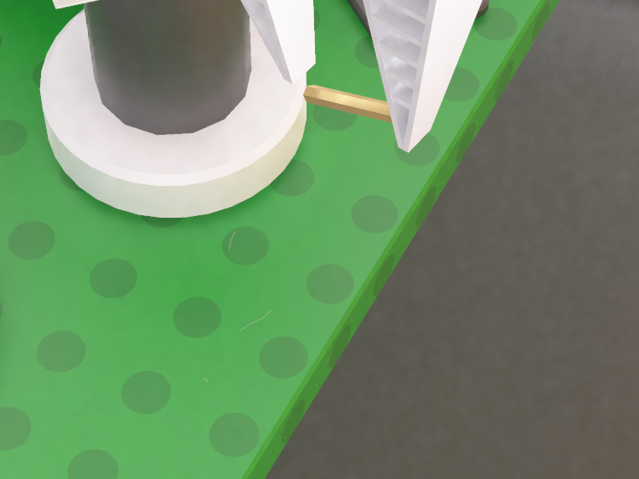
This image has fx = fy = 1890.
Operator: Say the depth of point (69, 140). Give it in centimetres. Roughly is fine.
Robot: 93 cm, roughly.
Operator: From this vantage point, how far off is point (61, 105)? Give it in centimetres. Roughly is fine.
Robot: About 94 cm from the camera.
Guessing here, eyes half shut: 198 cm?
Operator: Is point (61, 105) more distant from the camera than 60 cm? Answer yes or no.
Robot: yes
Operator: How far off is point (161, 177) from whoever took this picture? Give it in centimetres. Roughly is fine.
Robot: Close to 92 cm.
